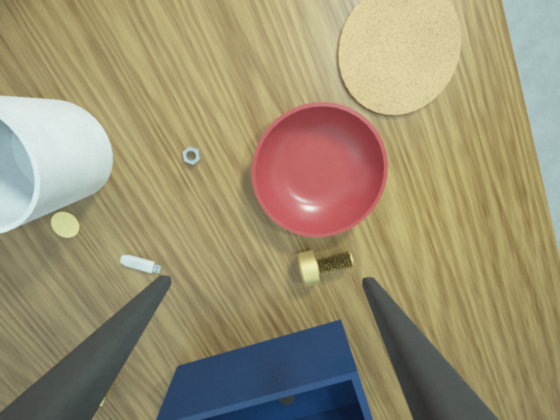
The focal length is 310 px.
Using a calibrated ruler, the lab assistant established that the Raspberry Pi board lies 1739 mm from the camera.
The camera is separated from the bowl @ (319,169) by 263 mm.
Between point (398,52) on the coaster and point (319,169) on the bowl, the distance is 106 mm.
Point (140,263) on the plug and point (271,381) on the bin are 156 mm apart.
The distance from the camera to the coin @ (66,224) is 277 mm.
